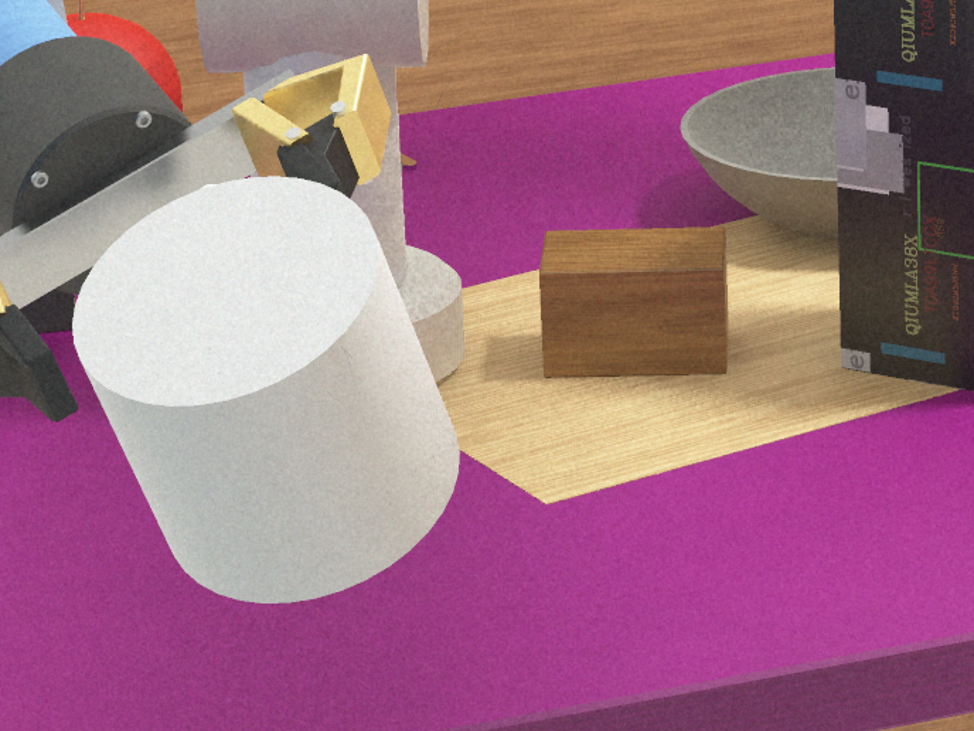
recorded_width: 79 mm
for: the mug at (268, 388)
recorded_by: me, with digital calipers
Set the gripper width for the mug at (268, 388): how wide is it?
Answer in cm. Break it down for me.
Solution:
Physical span = 7.9 cm (your figure)
There's nothing to calculate: the width is 7.9 cm.
